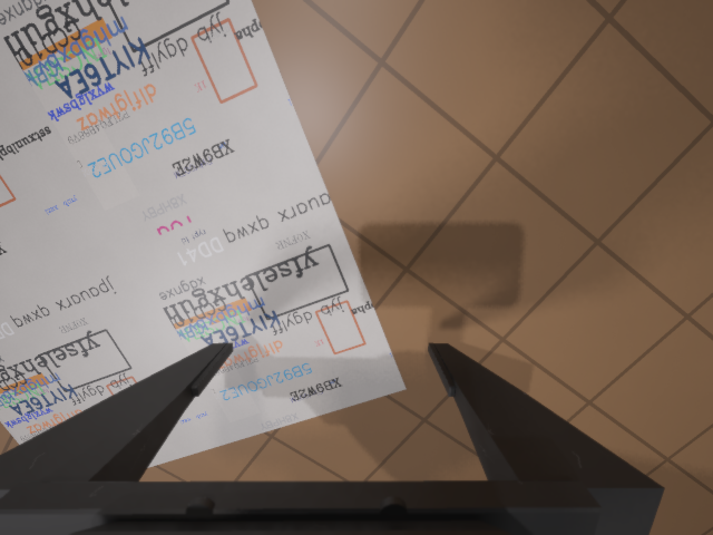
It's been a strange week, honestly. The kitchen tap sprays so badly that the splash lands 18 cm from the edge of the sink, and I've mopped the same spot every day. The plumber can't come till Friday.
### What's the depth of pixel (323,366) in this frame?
Roughly 14.3 cm.

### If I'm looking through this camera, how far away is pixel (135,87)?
Roughly 11.3 cm.

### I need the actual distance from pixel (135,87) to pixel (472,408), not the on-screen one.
Roughly 16.4 cm.

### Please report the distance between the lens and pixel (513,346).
Roughly 13.7 cm.

